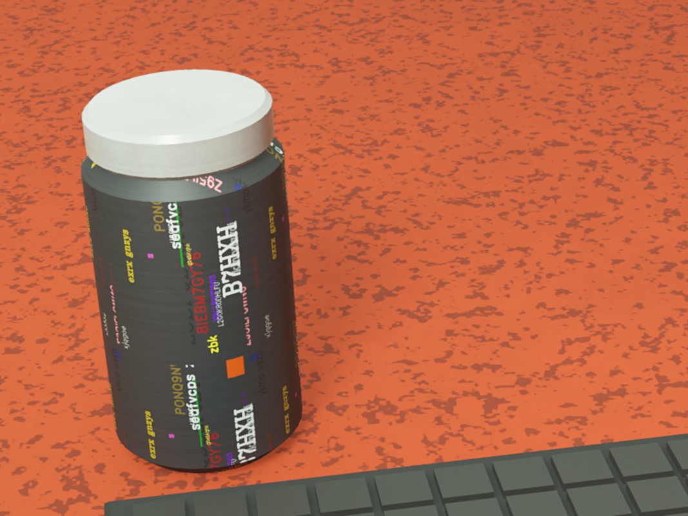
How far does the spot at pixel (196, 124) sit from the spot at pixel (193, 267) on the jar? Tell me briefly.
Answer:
About 1.8 inches.
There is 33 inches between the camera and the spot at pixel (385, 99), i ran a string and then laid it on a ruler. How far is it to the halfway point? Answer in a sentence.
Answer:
That would be 16.5 inches.
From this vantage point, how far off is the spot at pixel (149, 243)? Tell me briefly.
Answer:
19.5 inches.
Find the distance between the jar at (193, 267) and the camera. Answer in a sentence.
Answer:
That's 19.6 inches.
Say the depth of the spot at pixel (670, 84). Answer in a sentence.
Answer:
The camera is 32.9 inches from the spot at pixel (670, 84).
